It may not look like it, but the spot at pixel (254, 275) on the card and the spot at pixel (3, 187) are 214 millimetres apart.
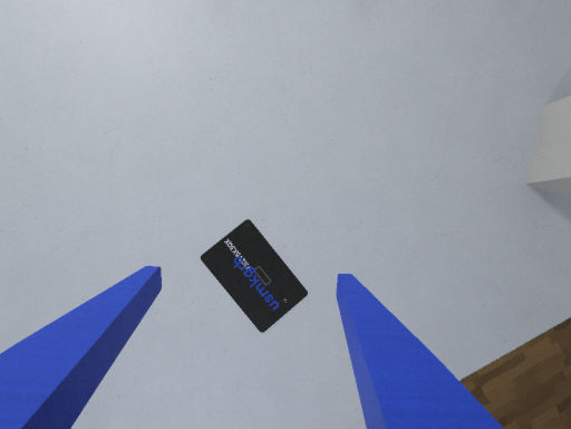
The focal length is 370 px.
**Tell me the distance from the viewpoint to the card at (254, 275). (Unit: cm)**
32

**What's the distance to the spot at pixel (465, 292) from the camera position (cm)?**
34.9

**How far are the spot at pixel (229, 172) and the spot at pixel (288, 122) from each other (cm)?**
7

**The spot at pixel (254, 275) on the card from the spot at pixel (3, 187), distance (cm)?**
21.4

